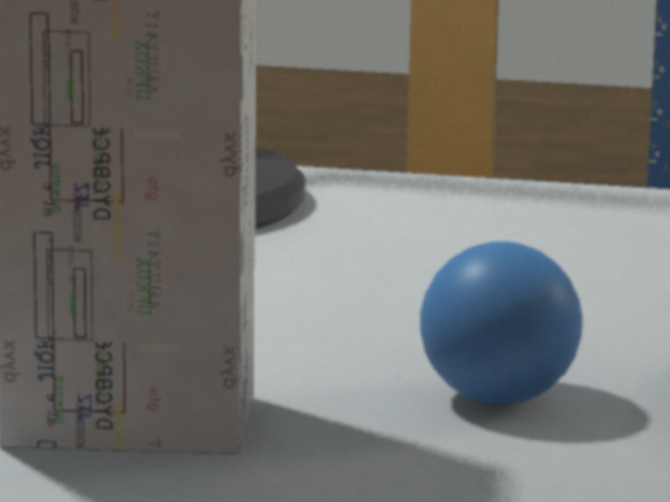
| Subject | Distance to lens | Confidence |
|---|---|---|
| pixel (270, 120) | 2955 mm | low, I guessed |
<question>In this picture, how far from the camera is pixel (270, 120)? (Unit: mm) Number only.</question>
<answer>5328</answer>
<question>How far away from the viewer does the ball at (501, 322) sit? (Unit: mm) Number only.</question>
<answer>1016</answer>
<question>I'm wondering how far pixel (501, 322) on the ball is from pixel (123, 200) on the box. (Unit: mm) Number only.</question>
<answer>159</answer>
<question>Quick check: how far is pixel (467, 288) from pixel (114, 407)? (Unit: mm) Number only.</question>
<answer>147</answer>
